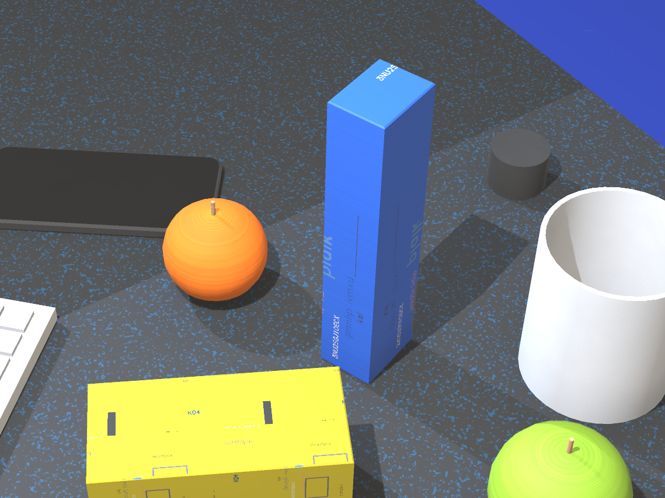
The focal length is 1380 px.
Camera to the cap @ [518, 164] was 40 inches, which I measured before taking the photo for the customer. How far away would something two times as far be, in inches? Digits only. 80
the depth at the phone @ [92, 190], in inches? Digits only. 40.2
